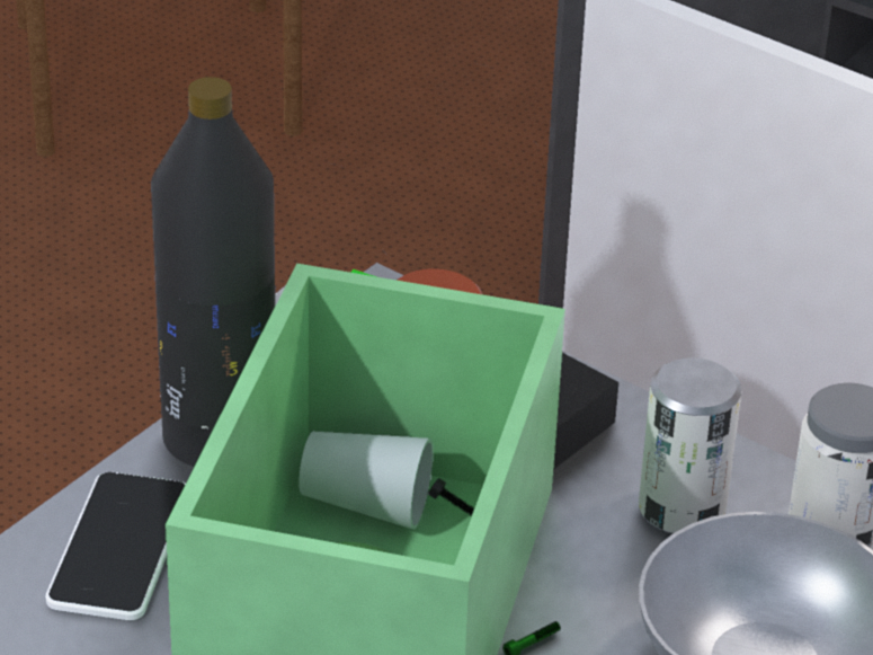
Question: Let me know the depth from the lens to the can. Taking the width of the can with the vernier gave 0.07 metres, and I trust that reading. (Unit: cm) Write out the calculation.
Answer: True span = 7.0 cm, as given
Opposite edges: (644, 441), (734, 451)
Apparent span = sqrt((734 - 644)^2 + (451 - 441)^2) = 91 px
Focal length ≈ 2620 px
Distance = focal length * true span / apparent span = 2620 * 7.0 / 91 = 201.5 cm
